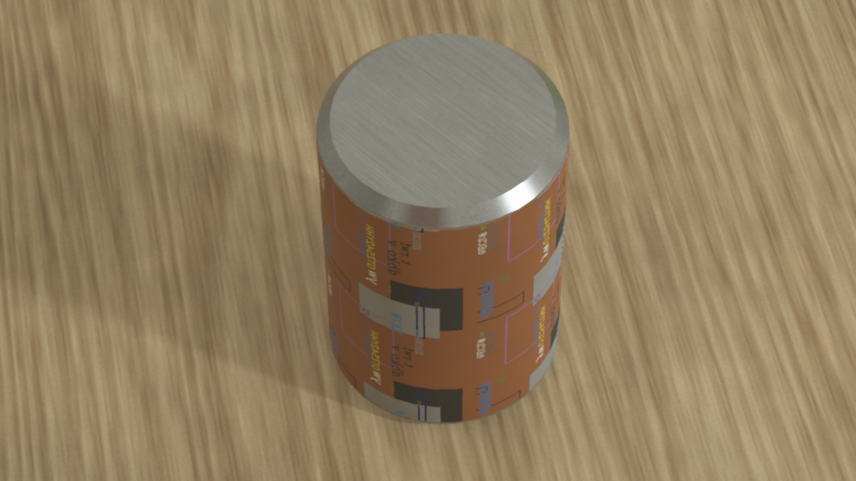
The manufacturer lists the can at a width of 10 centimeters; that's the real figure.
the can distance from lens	98 centimeters.
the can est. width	10 centimeters.
